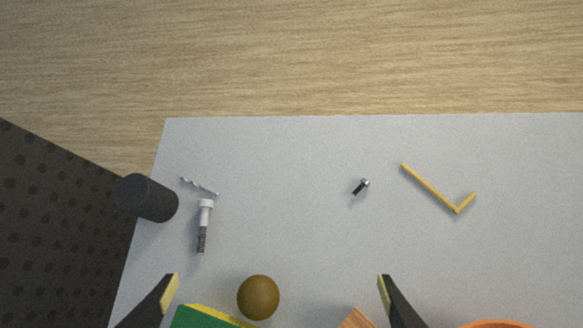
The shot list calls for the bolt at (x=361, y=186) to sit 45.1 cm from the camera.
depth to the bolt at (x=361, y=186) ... 35.3 cm
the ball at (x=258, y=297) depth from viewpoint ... 29.9 cm
